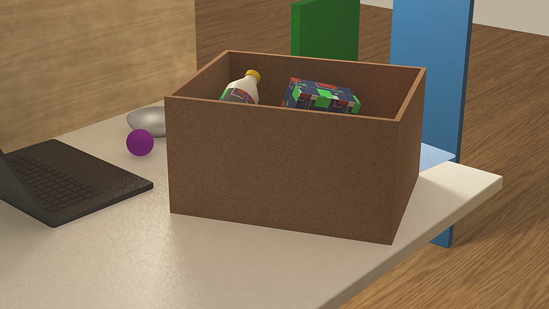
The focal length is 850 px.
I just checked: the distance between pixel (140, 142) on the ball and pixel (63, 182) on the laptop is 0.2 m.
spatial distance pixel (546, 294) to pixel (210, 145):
2 m
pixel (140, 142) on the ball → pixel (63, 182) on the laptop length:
0.2 m
